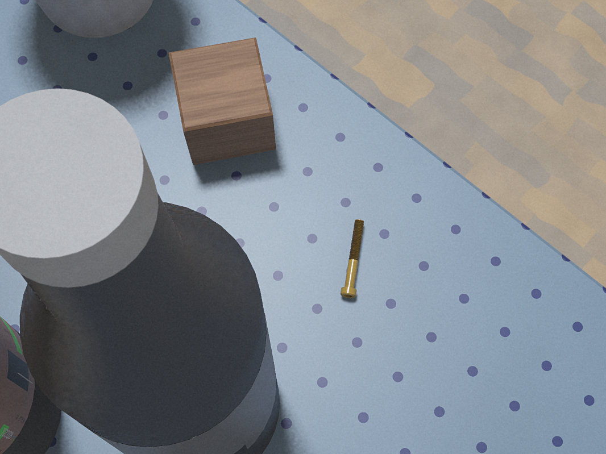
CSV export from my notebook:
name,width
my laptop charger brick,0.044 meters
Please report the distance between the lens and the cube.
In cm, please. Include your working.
Physical size: about 3.4 cm
Endpoints: (179, 109), (267, 92)
Size in the image = sqrt((267 - 179)^2 + (109 - 92)^2) = 90 px
Focal length: about 1020 px
Distance = focal length * physical size / size in the image = 1020 * 3.4 / 90 = 38.5 cm
